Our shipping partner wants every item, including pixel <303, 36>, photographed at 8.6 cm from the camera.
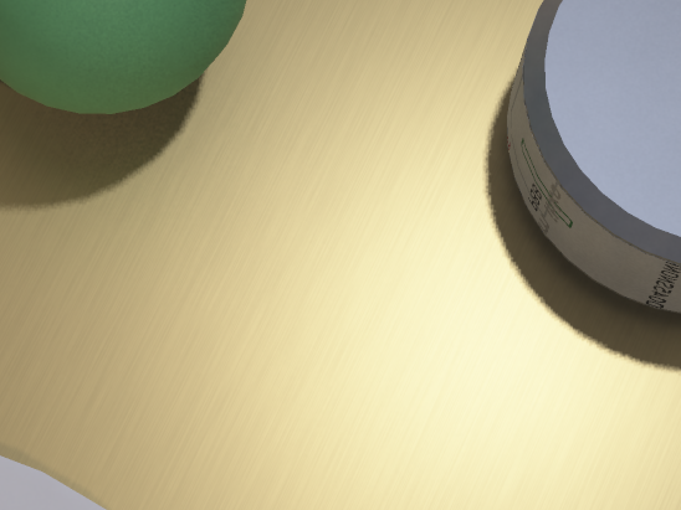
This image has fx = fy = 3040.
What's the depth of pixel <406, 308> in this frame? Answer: Around 66.5 cm
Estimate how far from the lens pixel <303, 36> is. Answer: Around 68.7 cm
